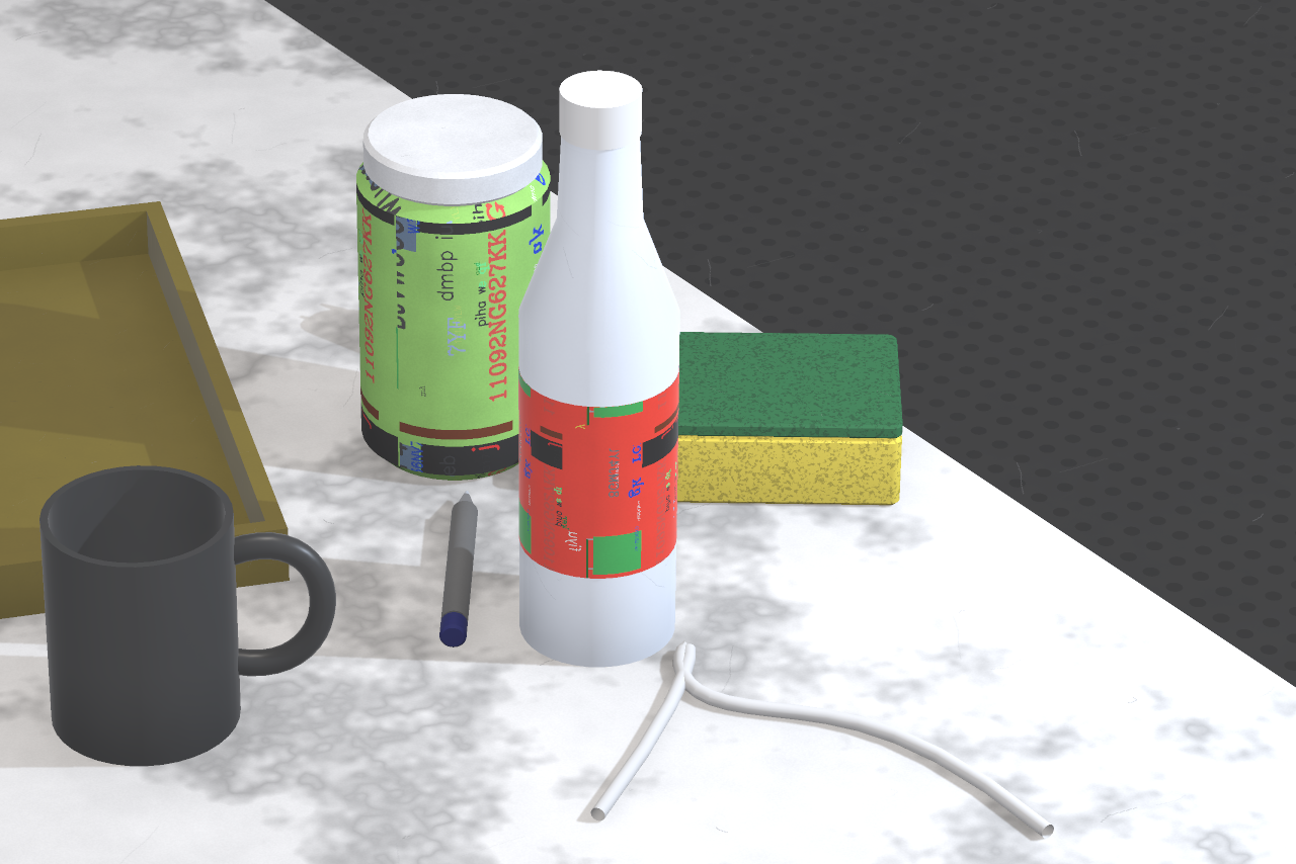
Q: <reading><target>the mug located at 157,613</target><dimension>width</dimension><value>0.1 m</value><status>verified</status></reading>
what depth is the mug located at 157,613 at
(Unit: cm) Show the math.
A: Physical size ≈ 10.0 cm (as stated)
Endpoints: (45, 621), (335, 604)
Size in the image = sqrt((335 - 45)^2 + (621 - 604)^2) = 290 px
Focal length ≈ 5100 px
Distance from the camera = focal length * physical size / size in the image = 5100 * 10.0 / 290 = 175.9 cm
